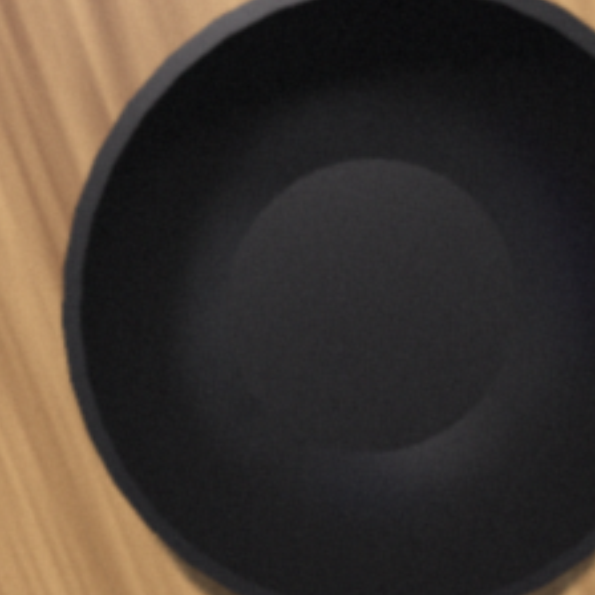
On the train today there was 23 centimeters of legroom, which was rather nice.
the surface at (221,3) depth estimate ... 19 centimeters.
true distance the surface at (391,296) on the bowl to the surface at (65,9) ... 8 centimeters.
